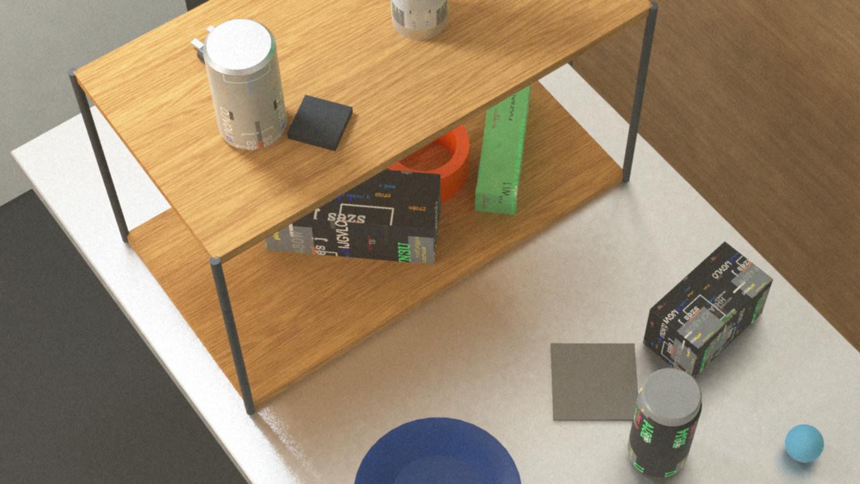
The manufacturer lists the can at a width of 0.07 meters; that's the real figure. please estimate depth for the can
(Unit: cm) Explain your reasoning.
Actual span = 7.0 cm, as given
Edges: (210, 90), (281, 79)
Apparent span = sqrt((281 - 210)^2 + (90 - 79)^2) = 72 px
Focal length ≈ 1590 px
Distance = focal length * actual span / apparent span = 1590 * 7.0 / 72 = 154.6 cm
